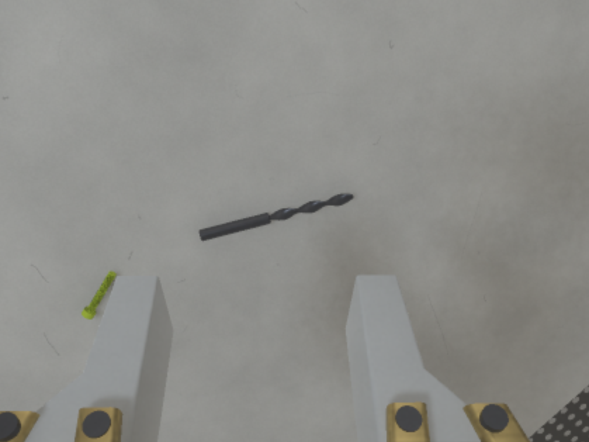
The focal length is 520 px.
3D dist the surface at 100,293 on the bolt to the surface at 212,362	74 mm.
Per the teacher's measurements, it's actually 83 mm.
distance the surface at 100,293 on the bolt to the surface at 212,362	83 mm.
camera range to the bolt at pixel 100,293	284 mm.
